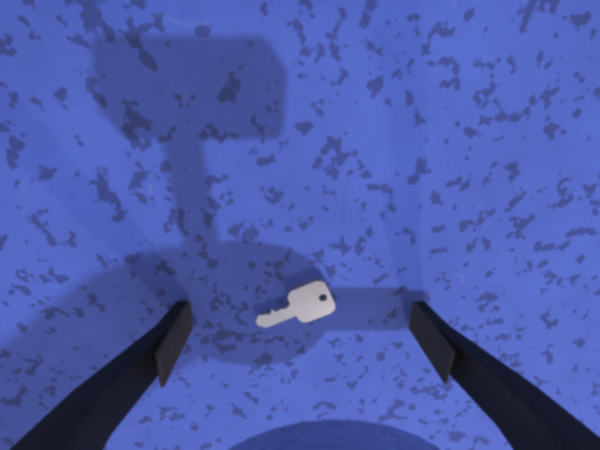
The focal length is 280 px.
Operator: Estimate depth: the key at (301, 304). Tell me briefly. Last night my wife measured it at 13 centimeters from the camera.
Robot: The stated value is 13 centimeters.
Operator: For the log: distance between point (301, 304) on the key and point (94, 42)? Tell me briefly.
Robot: 12.9 centimeters
